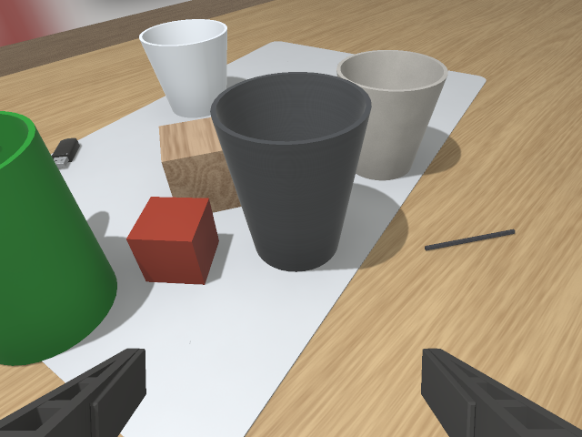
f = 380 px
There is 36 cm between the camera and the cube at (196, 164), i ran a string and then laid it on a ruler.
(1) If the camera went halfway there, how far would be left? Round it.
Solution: 18 cm
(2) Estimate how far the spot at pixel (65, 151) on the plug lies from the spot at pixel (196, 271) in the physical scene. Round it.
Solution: 29 cm
